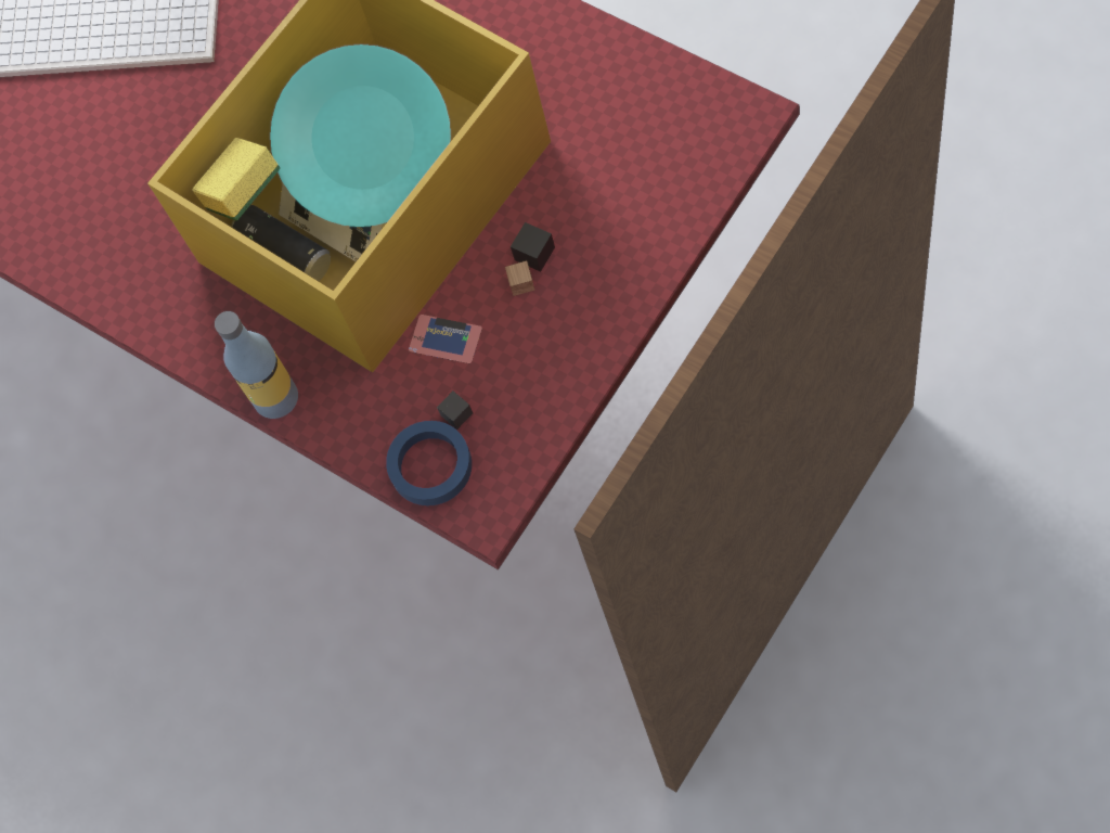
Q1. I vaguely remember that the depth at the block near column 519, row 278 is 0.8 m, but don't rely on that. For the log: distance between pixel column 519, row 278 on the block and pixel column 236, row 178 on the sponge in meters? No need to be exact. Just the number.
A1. 0.4

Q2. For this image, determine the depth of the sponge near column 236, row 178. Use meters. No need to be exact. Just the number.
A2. 2.5

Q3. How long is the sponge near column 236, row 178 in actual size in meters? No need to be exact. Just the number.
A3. 0.1

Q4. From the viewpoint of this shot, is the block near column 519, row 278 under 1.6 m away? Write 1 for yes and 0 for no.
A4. 0

